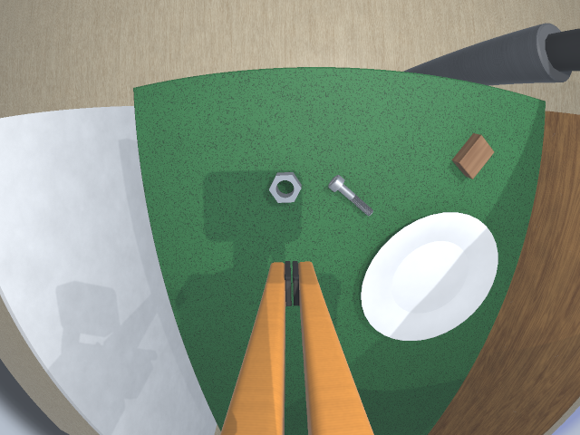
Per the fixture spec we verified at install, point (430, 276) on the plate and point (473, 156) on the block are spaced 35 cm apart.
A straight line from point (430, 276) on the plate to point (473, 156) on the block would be 35 cm long.
